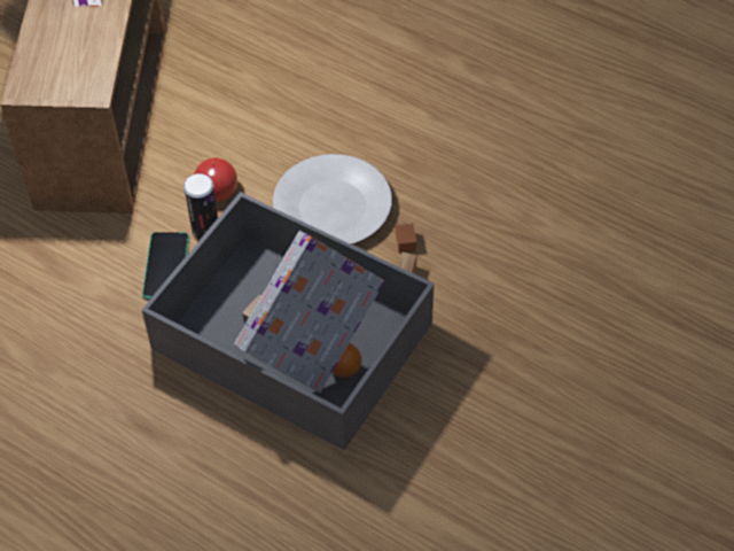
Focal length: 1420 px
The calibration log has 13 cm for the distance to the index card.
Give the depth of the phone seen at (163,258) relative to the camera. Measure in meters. 2.61 m.
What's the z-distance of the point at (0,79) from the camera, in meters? Maybe 2.9 m.
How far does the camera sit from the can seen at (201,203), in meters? 2.55 m or so.
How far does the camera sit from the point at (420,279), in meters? I'd estimate 2.44 m.
